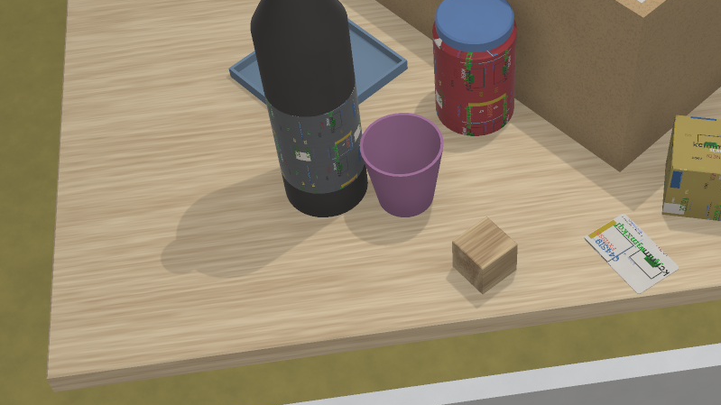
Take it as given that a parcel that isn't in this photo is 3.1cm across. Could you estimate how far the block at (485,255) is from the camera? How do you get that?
True size ~ 6.2 cm
Edges: (463, 233), (506, 276)
Size in the image = sqrt((506 - 463)**2 + (276 - 233)**2) = 61 px
Focal length ~ 1170 px
Depth = focal length * true size / size in the image = 1170 * 6.2 / 61 = 118.9 cm
